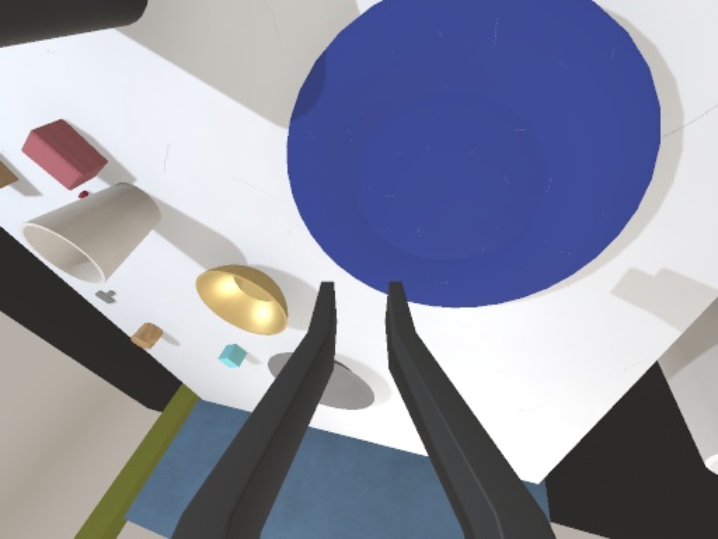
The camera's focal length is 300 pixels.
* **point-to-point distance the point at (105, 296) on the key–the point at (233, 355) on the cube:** 22.4 cm.
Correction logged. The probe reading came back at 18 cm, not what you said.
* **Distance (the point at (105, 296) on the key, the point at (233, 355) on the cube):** 18 cm.
